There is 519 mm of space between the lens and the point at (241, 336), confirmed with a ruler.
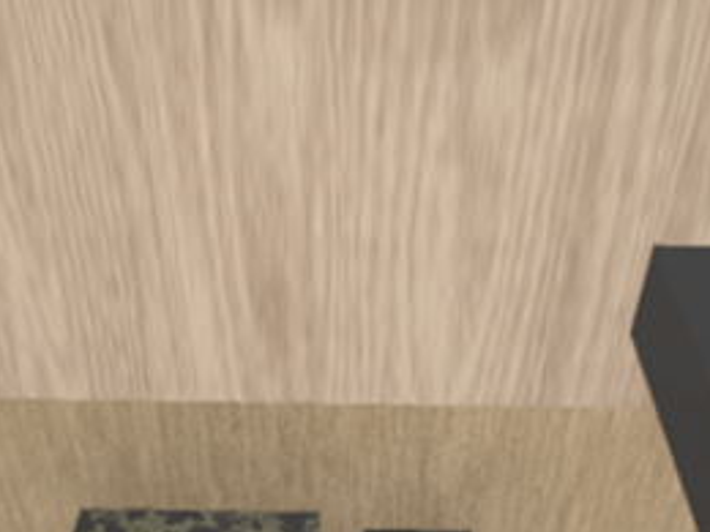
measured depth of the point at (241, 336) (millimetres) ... 519
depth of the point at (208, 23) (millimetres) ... 392
